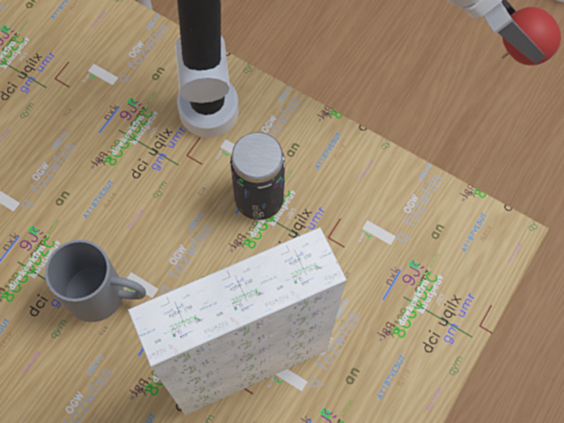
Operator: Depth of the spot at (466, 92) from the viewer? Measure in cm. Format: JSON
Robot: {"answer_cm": 193.8}
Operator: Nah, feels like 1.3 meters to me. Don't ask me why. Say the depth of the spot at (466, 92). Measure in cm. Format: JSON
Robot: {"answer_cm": 193.8}
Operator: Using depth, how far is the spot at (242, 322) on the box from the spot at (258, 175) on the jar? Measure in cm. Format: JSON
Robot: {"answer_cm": 27}
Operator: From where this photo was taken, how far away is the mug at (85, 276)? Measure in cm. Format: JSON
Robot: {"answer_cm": 107.3}
